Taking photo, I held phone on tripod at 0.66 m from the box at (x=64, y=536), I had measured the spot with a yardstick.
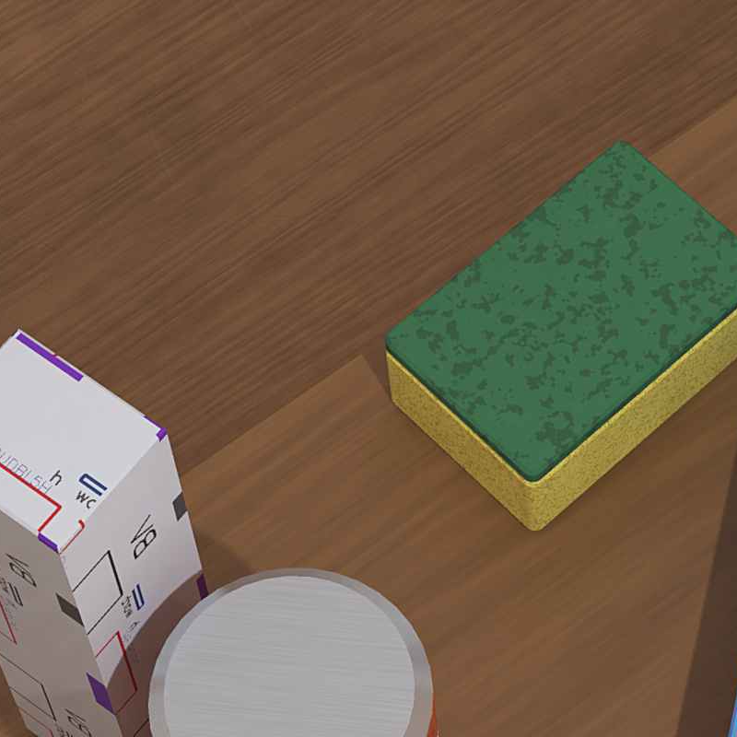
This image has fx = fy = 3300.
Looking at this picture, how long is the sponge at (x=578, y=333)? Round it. 0.09 m.
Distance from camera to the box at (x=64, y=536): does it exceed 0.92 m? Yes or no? No.
